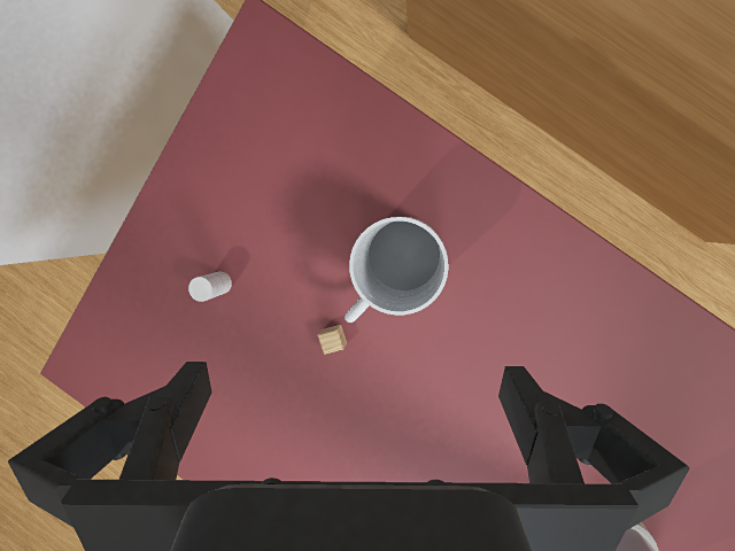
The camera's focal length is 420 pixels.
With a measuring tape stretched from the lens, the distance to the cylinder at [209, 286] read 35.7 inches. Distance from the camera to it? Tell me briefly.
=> Depth: 35.7 inches.
